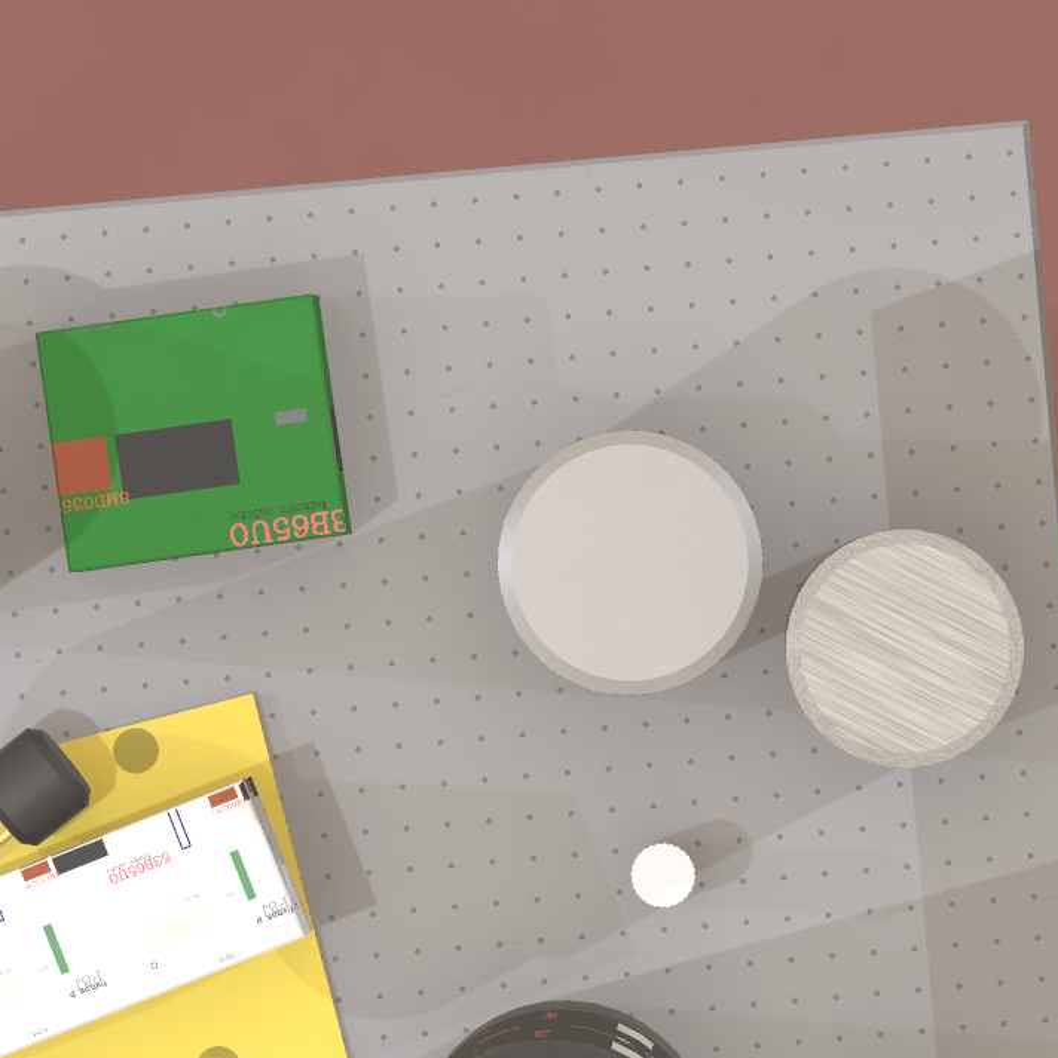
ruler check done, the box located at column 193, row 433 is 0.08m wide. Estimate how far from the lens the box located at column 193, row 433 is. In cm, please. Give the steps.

True span = 8.0 cm (from the question)
Edges: (52, 453), (334, 413)
Span in pixels = √((334 - 52)² + (453 - 413)²) = 285 px
Focal length ≈ 6570 px
Distance = focal length × true span / span in pixels = 6570 × 8.0 / 285 = 184.4 cm
